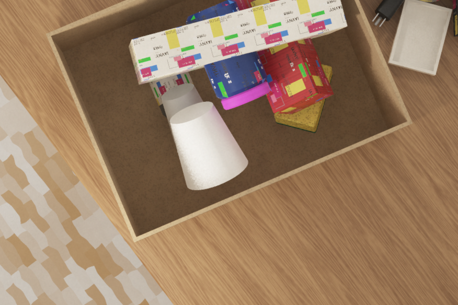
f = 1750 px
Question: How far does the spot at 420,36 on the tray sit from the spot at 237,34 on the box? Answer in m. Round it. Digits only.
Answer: 0.4

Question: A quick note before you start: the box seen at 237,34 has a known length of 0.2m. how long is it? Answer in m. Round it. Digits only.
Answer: 0.2

